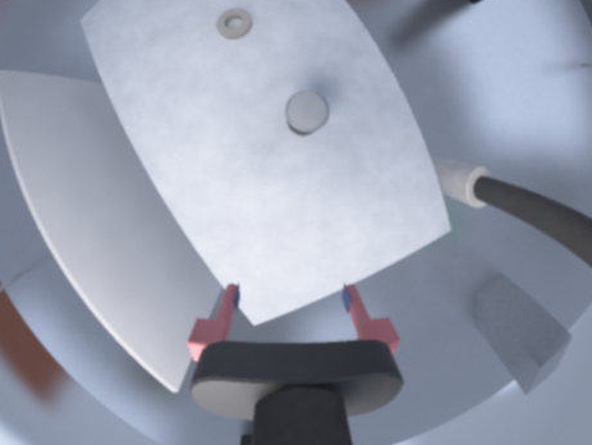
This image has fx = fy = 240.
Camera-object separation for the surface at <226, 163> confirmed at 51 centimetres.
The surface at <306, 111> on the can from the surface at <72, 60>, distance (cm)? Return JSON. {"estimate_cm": 244.8}
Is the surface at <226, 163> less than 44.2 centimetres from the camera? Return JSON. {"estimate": false}
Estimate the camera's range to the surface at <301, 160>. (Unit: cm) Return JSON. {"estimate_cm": 51.2}
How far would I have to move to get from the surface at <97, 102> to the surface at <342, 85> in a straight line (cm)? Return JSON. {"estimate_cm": 98.2}
